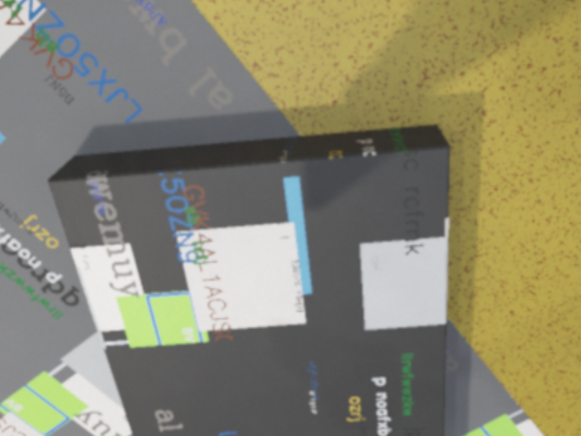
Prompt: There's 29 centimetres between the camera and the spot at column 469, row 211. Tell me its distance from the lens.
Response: 29 centimetres.

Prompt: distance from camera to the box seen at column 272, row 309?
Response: 27.8 centimetres.

